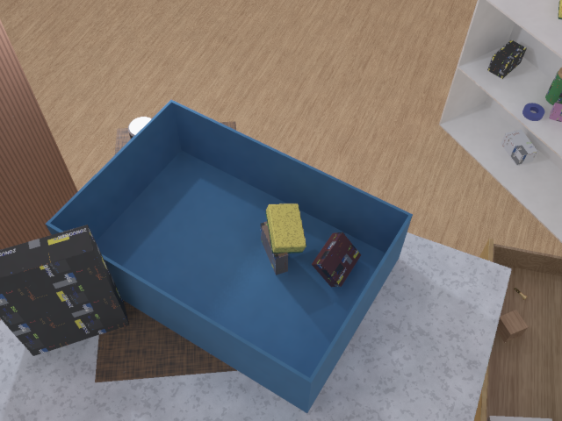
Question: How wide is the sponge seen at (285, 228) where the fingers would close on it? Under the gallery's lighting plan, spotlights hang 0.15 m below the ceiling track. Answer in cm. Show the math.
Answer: Distance from the camera ≈ 127.2 cm
Edge pixels: (268, 231), (302, 225)
Span in pixels = √((302 - 268)² + (231 - 225)²) = 35 px
Focal length ≈ 610 px
Actual span = distance from the camera · span in pixels / focal length = 127.2 · 35 / 610 = 7.3 cm
